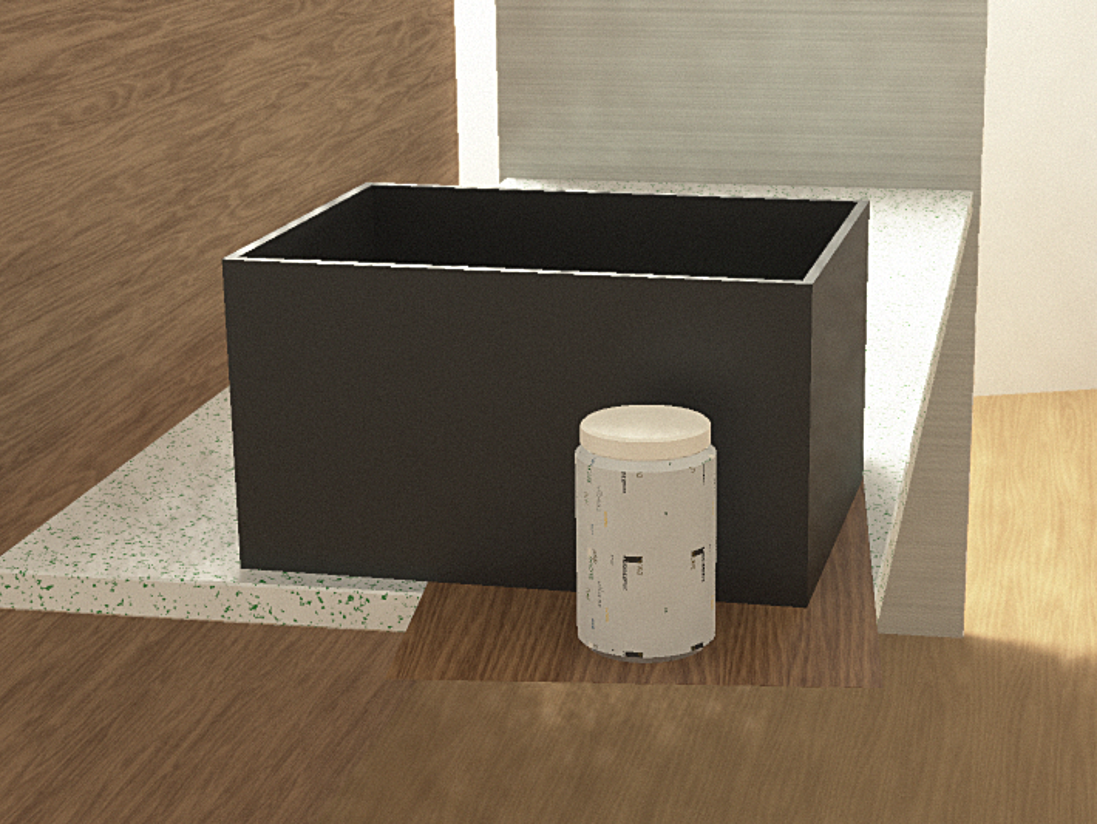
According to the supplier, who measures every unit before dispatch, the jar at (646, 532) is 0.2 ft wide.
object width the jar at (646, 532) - 0.2 ft
